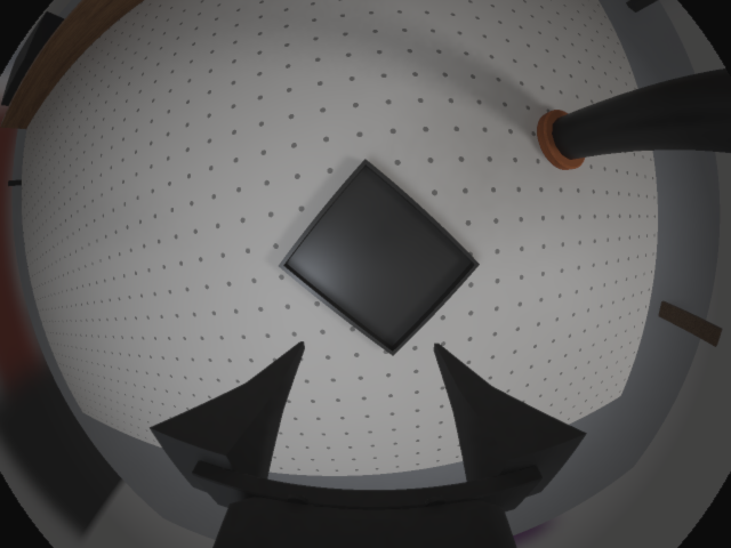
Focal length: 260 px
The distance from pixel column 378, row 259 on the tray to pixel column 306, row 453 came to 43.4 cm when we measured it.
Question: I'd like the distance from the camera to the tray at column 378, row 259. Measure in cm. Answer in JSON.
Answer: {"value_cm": 34.4}

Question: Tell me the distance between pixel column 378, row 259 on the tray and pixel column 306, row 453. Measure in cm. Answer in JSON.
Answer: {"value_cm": 43.4}

